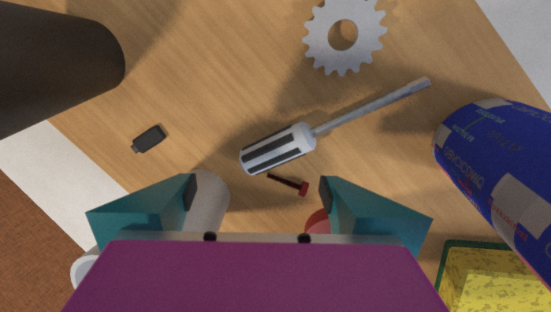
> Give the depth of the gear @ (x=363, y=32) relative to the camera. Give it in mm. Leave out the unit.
137
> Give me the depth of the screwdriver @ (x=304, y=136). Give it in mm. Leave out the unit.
158
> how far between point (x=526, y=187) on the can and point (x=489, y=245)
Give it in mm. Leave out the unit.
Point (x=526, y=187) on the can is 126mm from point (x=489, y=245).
126
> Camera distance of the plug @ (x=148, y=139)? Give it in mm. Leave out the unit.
197
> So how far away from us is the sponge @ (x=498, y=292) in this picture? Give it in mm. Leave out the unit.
178
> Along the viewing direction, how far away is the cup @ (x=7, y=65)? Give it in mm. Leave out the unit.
96
